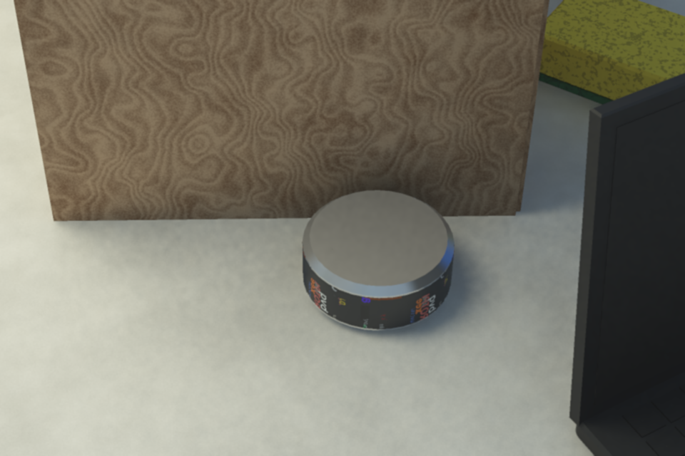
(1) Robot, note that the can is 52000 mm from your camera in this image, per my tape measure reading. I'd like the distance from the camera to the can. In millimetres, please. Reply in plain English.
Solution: 52000 mm can't be right. It looks like about 762 mm.
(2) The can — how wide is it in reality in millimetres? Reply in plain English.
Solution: 83 mm
